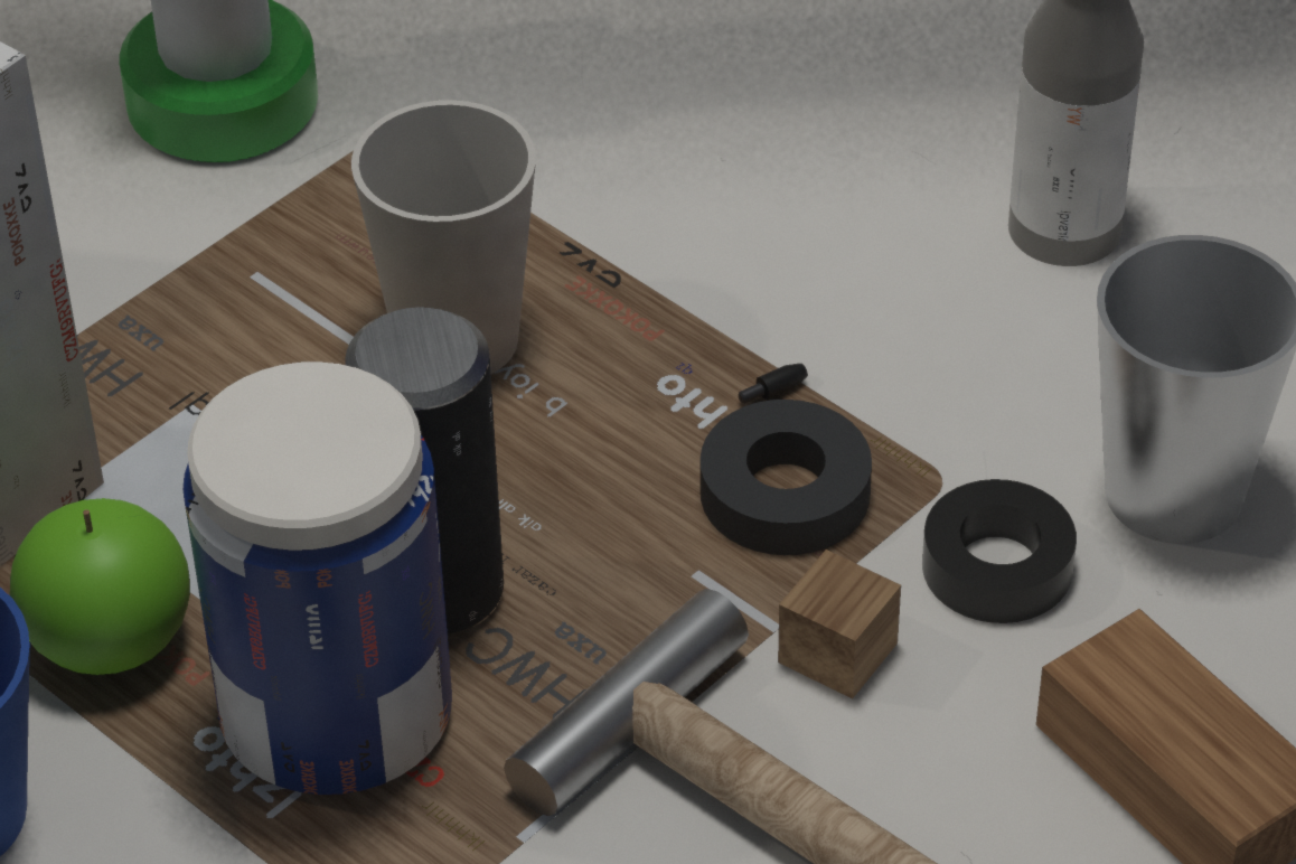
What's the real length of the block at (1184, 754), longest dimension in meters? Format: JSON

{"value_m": 0.11}

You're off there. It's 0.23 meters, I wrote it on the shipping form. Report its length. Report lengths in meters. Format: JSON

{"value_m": 0.23}

